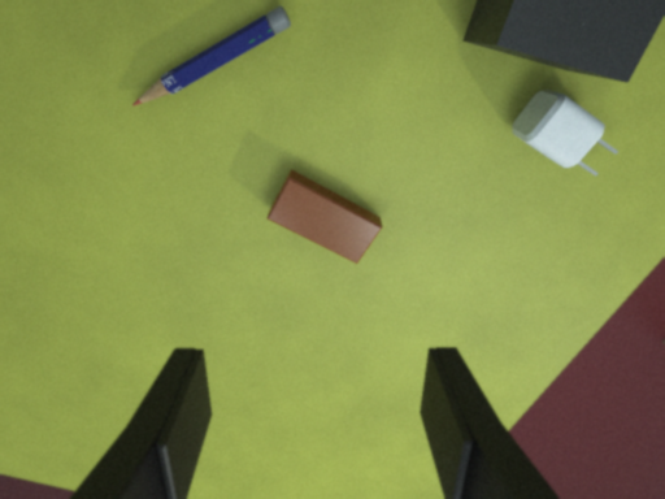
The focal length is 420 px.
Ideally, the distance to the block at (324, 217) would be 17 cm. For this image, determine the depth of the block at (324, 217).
22.3 cm
